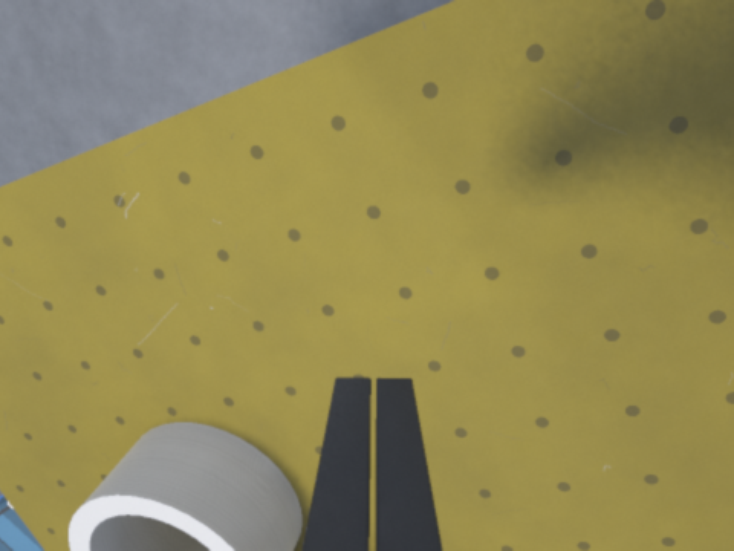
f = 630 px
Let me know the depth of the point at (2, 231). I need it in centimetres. 28.3 cm from the camera.
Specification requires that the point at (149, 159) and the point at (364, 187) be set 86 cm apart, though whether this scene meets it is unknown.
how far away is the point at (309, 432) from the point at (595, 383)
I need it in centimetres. Estimated: 12.7 cm.
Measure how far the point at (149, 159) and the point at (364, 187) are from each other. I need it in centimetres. Approximately 8.7 cm.
